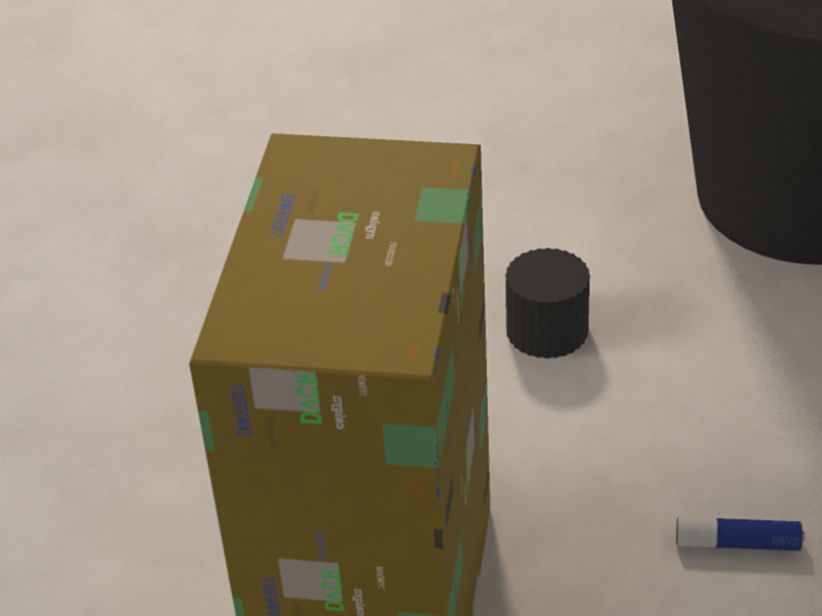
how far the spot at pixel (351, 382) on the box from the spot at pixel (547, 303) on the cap about 0.23m
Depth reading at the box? about 0.446m
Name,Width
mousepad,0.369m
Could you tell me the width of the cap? about 0.033m
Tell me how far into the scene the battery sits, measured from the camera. about 0.604m
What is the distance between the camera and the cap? about 0.667m
